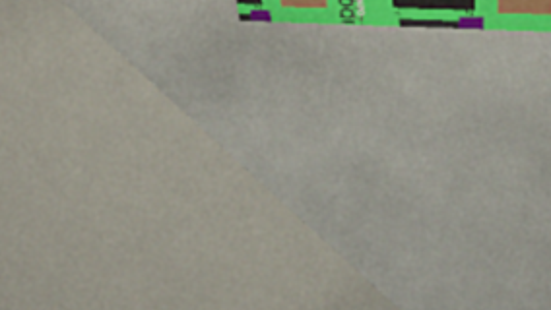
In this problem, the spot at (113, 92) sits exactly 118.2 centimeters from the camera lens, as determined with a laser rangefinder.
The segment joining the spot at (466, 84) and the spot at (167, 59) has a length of 9.3 centimeters.
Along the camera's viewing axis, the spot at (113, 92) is 118.2 centimeters out.
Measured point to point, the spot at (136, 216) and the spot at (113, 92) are 20 centimeters apart.
